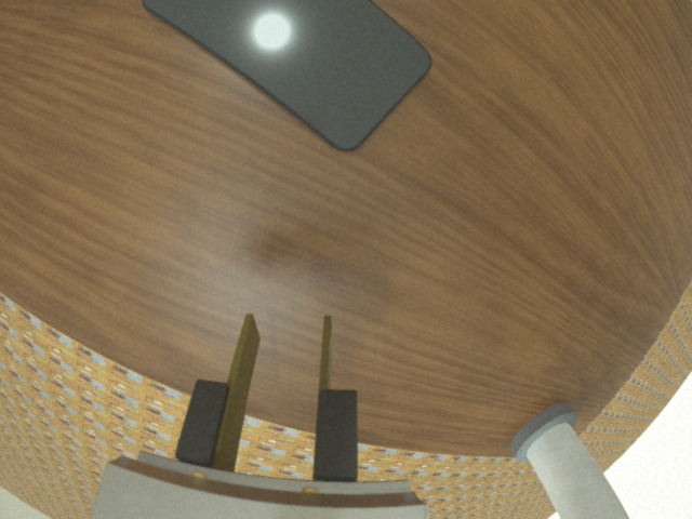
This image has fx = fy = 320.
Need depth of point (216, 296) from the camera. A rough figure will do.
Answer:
About 0.18 meters
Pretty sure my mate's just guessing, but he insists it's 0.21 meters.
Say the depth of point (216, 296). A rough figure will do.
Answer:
About 0.18 meters
